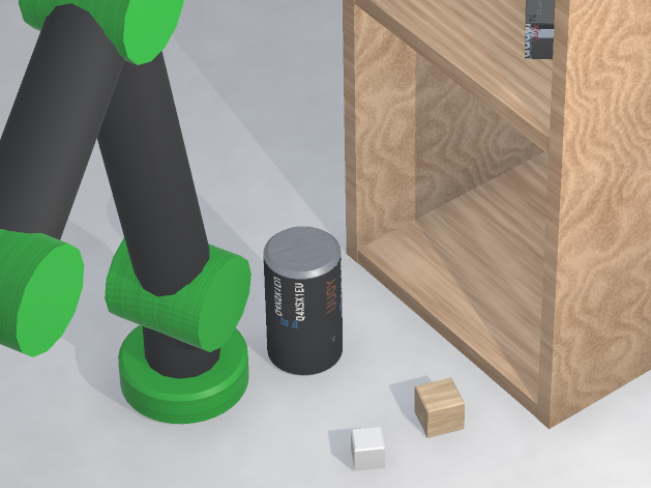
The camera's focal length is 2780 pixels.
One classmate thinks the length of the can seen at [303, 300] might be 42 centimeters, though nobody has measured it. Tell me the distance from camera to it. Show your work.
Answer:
True size ≈ 13.3 cm
Edge pixels: (301, 226), (304, 375)
Apparent size = √((304 − 301)² + (375 − 226)²) = 149 px
Distance from the camera = focal length × true size / apparent size = 2780 × 13.3 / 149 = 248.1 cm
